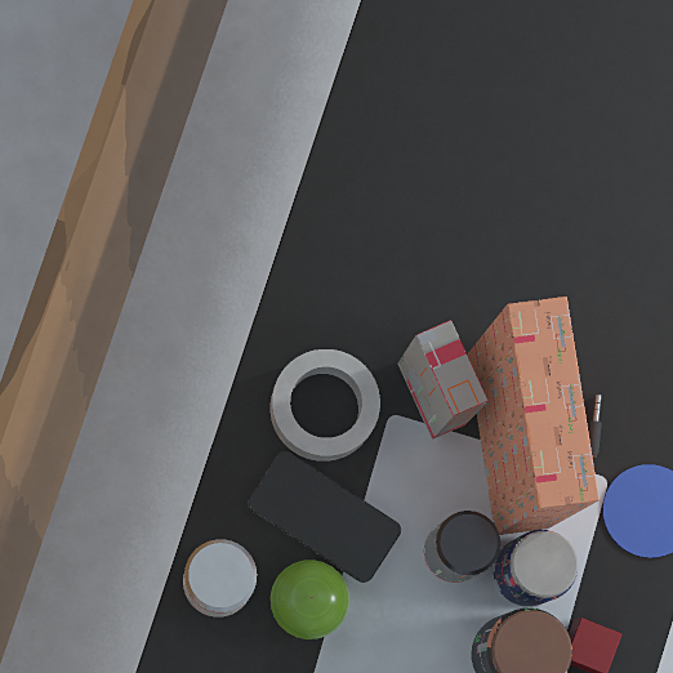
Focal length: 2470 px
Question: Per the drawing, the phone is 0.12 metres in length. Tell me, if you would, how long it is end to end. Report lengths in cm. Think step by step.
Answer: Actual span = 12.0 cm (as stated)
So the length is 12.0 cm.
